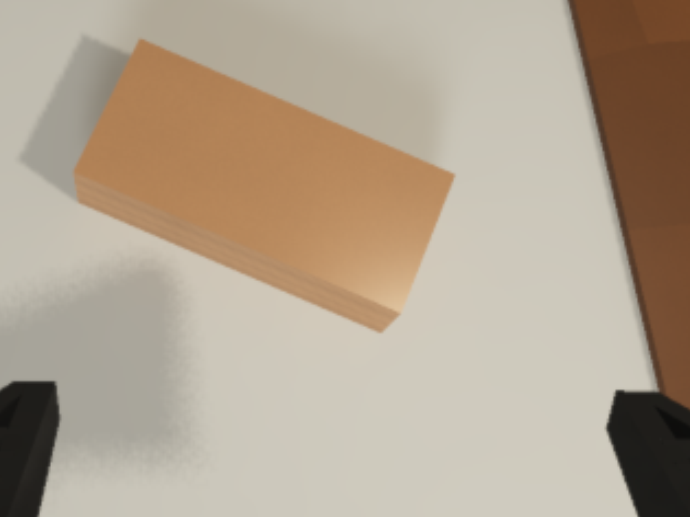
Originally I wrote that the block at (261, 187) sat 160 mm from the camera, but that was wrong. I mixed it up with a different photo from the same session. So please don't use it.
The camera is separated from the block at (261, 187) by 196 mm.
